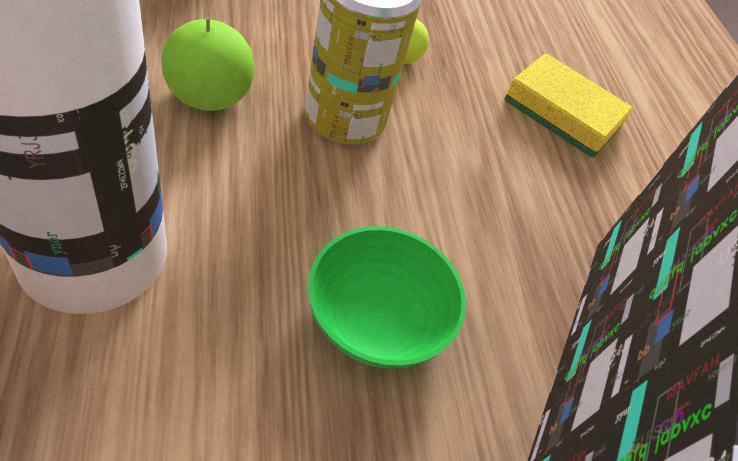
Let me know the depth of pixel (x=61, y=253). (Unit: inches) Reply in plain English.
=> Roughly 12.4 in.
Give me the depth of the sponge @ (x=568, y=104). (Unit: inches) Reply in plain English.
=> The sponge @ (x=568, y=104) sits about 20.9 in away.
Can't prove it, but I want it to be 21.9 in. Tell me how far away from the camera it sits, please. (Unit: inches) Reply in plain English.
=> The camera is 20.9 in from the sponge @ (x=568, y=104).
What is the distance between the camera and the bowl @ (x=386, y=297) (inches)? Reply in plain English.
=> Depth: 15.9 in.
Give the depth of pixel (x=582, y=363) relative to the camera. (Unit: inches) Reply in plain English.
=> Approximately 13.8 in.
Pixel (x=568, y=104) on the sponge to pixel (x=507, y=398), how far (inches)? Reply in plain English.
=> roughly 10.6 in
